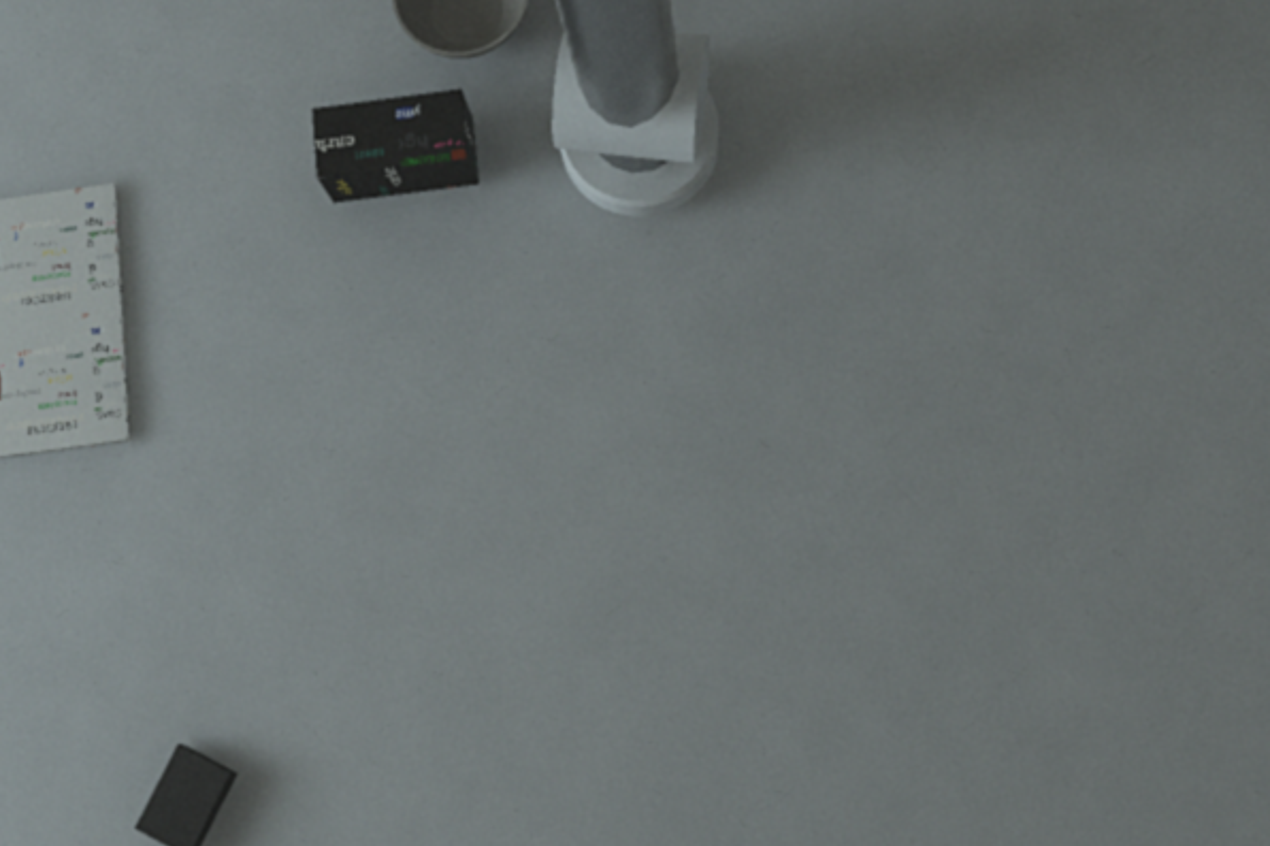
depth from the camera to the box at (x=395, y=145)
Approx. 1.72 m.

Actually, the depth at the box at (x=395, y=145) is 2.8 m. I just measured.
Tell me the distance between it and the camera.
2.8 m.

